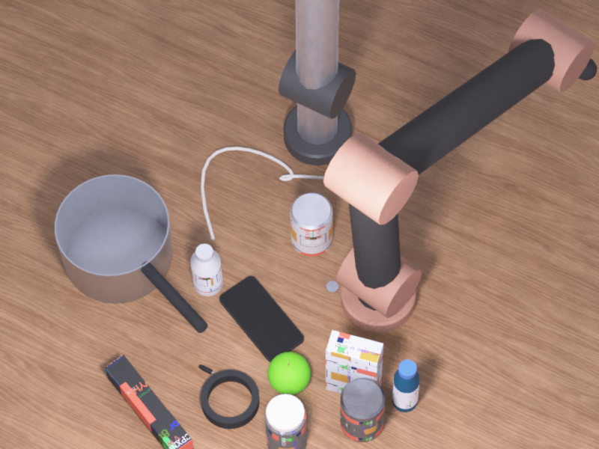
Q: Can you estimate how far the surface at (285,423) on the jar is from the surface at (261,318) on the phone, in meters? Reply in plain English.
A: About 0.28m apart.
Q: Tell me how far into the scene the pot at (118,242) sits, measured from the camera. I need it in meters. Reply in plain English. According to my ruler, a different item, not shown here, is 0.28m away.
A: I'd say 3.55m.
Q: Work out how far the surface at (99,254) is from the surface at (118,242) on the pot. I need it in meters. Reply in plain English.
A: Close to 0.04m.
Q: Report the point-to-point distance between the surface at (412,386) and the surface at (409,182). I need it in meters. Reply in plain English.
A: roughly 0.43m
